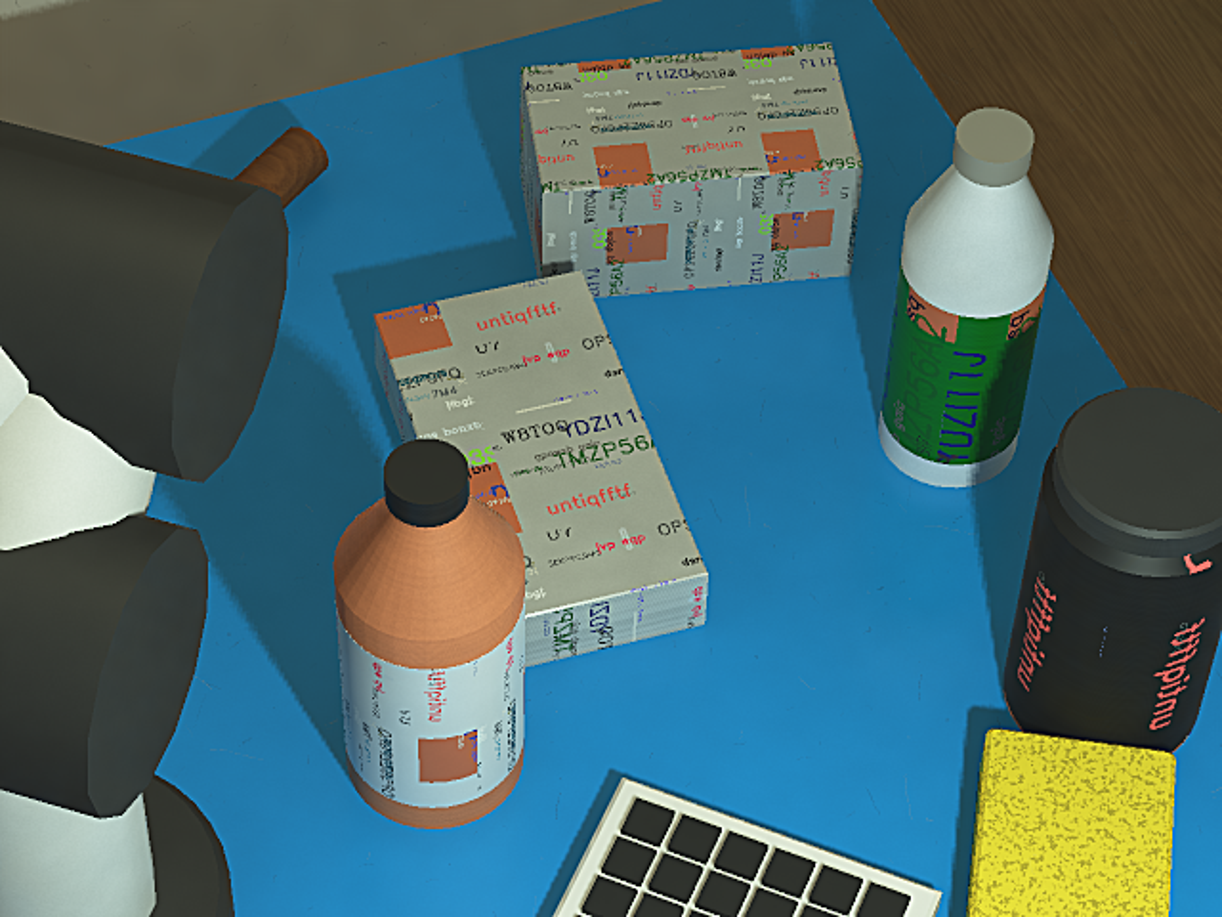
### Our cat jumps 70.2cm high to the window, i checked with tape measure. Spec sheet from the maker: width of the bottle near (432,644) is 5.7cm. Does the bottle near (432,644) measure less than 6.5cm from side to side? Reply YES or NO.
YES

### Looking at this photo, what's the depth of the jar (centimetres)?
That's 100cm.

